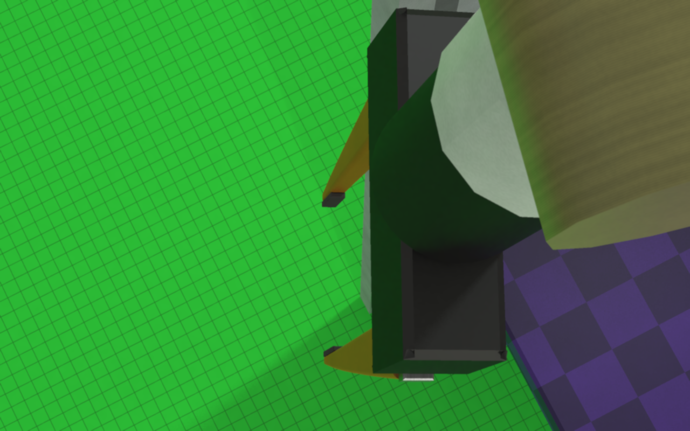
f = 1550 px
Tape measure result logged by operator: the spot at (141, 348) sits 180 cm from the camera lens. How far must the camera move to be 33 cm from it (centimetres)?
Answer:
147 cm
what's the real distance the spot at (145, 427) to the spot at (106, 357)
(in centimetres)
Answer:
9.3 cm
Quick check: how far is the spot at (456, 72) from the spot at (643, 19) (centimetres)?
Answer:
9 cm
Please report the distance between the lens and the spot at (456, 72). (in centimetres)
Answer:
36.9 cm
